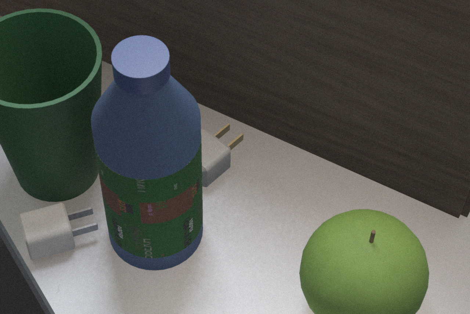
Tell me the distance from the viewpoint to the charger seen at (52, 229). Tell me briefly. It's roughly 0.6 metres from the lens.
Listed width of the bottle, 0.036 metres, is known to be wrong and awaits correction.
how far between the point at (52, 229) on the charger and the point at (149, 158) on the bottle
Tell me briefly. approx 0.113 metres
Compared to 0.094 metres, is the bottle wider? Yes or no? No.
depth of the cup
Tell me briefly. I'd estimate 0.569 metres.
